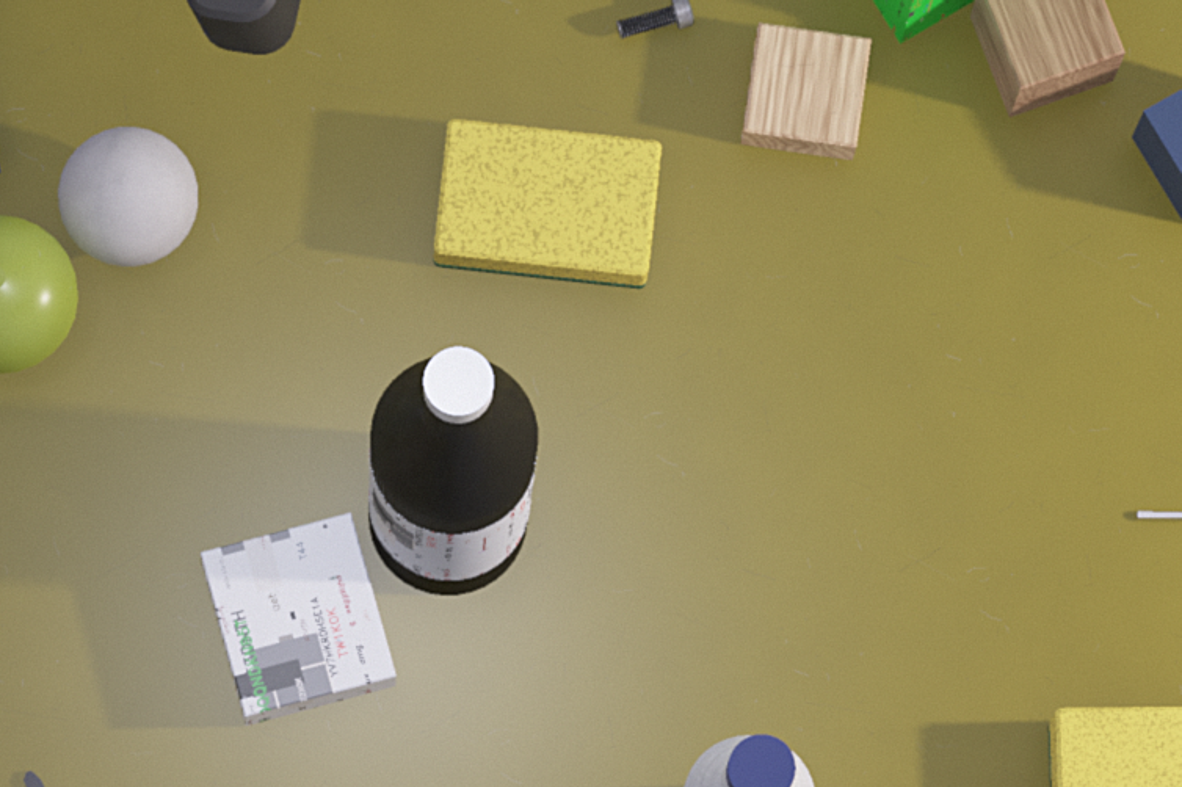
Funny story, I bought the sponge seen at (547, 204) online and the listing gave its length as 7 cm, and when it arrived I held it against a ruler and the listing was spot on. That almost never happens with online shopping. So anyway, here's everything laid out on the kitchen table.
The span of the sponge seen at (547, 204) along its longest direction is 7 cm.
